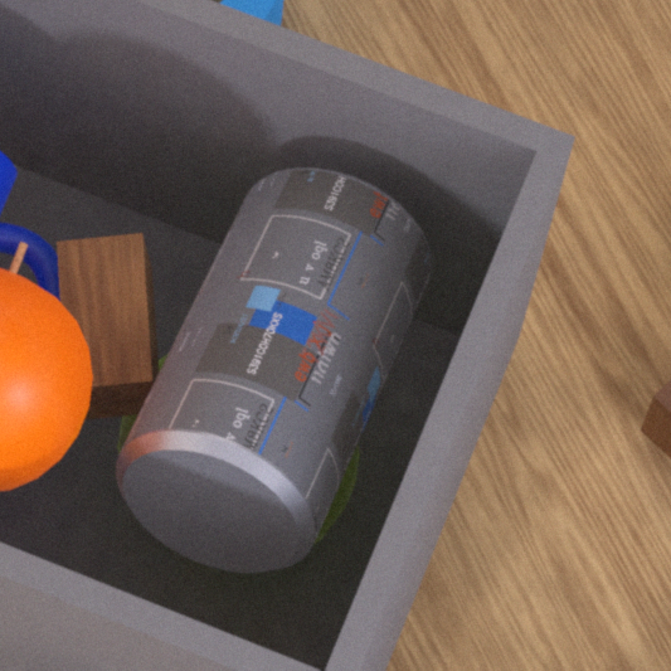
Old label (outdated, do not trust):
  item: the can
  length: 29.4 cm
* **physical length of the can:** 13.3 cm
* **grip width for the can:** 6.5 cm
